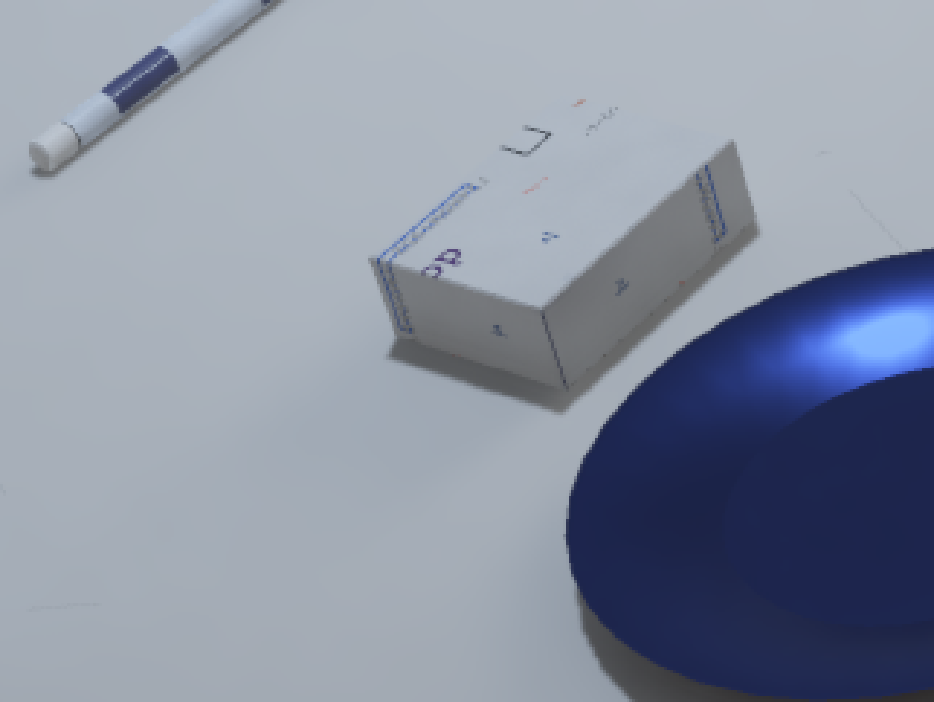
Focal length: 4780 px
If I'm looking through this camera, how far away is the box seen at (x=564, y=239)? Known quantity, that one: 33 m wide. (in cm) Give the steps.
33 m can't be right, so I'll go by the picture.
Actual size ≈ 10.8 cm
Endpoints: (438, 349), (691, 132)
Size in the image = √((691 − 438)² + (349 − 132)²) = 333 px
Distance from the camera = focal length × actual size ÷ size in the image = 4780 × 10.8 ÷ 333 = 155.0 cm
